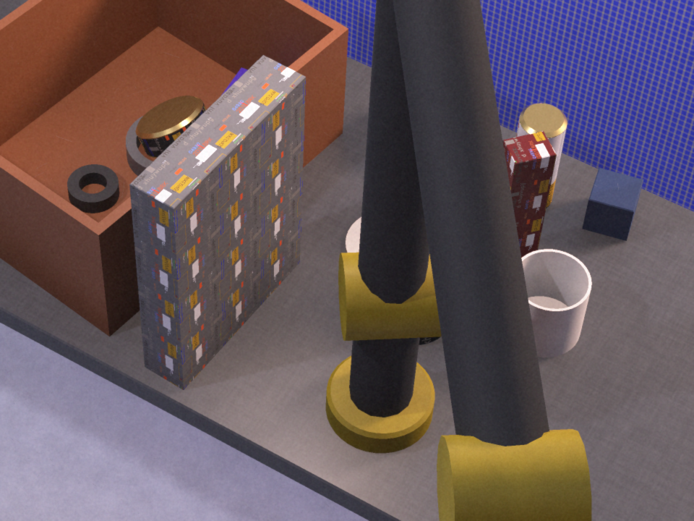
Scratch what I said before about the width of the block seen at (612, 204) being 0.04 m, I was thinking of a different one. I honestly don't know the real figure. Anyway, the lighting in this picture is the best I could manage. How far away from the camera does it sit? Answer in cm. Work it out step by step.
True size ≈ 5.3 cm
Endpoints: (589, 197), (635, 210)
Apparent size = √((635 − 589)² + (210 − 197)²) = 48 px
Focal length ≈ 1750 px
Distance from the camera = focal length × true size / apparent size = 1750 × 5.3 / 48 = 193.2 cm
